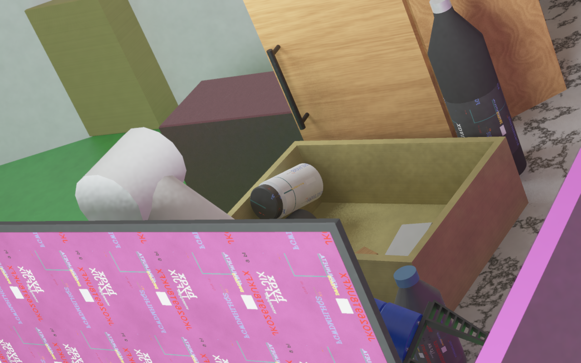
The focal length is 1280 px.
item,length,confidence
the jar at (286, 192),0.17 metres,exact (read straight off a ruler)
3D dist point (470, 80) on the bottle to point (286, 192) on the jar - 0.45 metres
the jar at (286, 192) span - 0.17 metres
